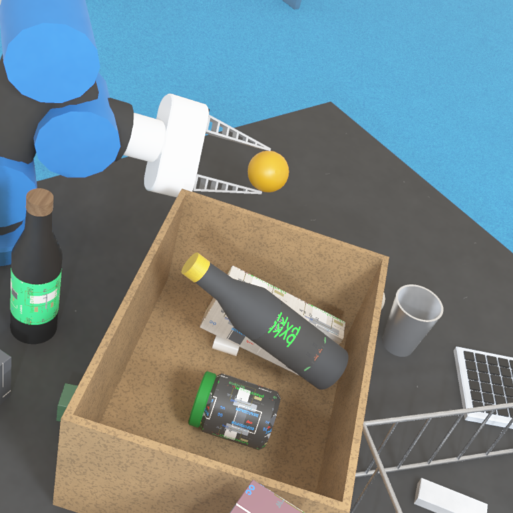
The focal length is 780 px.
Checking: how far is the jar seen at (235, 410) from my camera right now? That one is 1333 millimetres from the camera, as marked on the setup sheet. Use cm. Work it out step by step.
Distance from the camera ≈ 133.3 cm, as given
There's nothing to calculate: the depth is 133.3 cm.
